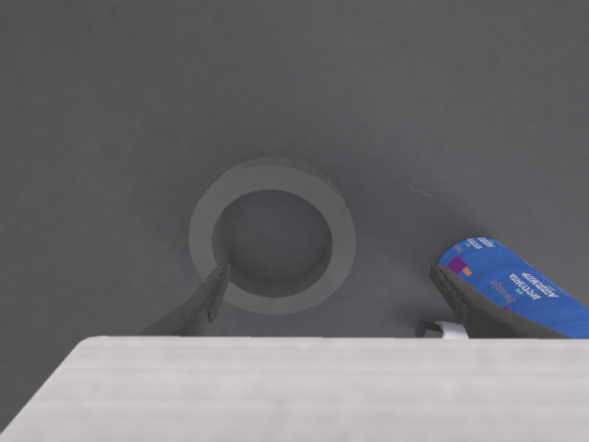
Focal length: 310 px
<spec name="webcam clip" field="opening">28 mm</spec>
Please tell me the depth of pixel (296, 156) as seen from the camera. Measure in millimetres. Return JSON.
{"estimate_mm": 193}
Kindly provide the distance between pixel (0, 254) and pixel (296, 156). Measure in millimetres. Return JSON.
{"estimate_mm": 229}
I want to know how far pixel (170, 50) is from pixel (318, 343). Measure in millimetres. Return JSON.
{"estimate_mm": 179}
